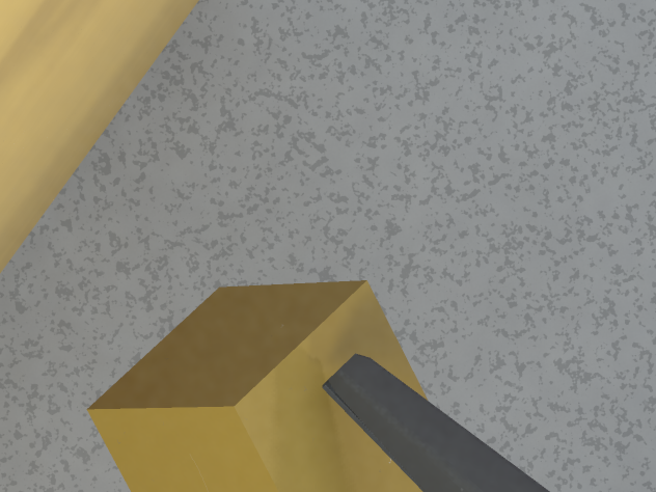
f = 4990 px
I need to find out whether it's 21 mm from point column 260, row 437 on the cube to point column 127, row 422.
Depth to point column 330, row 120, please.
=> 1665 mm.
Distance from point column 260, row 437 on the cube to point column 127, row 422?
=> 23 mm.
